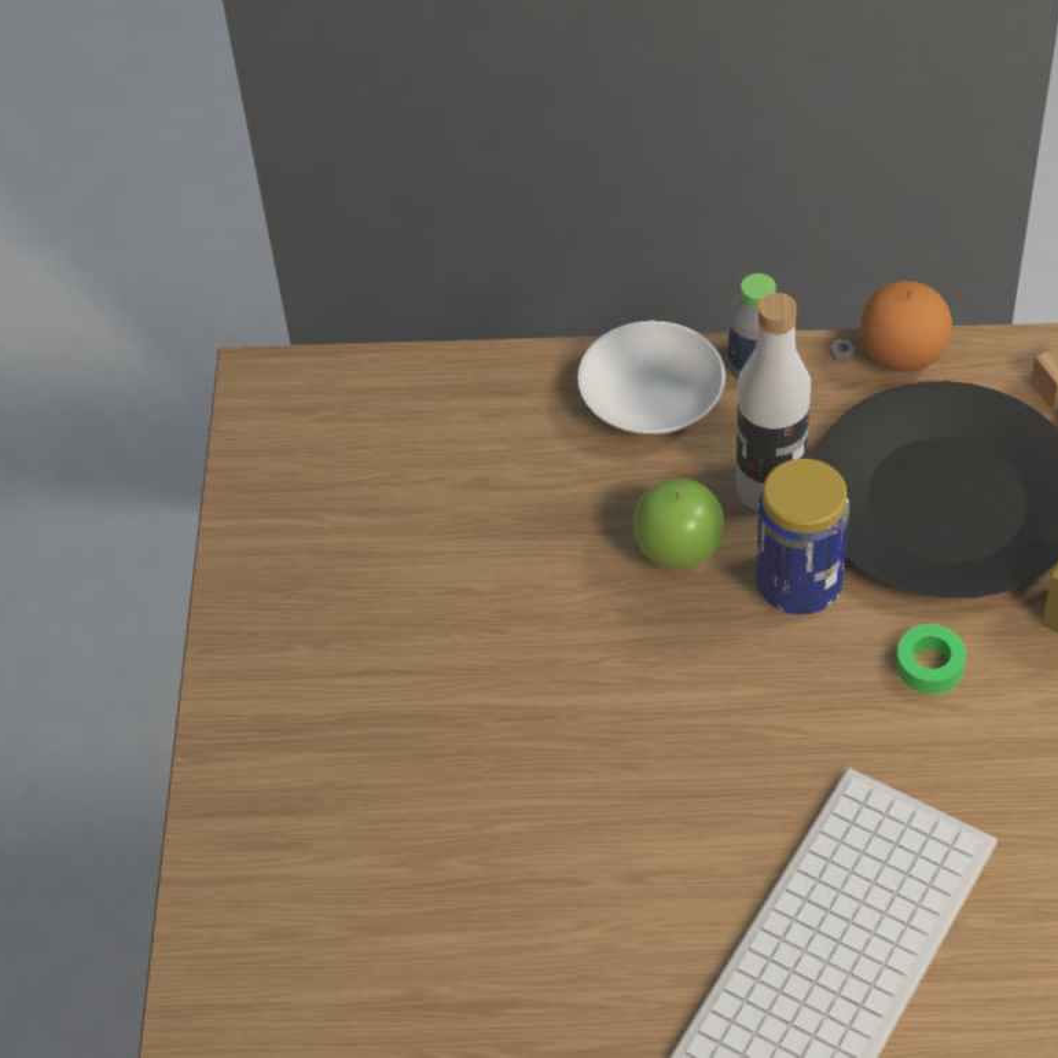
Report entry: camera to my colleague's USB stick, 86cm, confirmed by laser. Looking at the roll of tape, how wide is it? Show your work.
Distance ≈ 194.7 cm
Edges: (896, 659), (965, 659)
Size in the image = 965 - 896 = 69 px
Focal length ≈ 2400 px
True size = distance * size in the image / focal length = 194.7 * 69 / 2400 = 5.6 cm
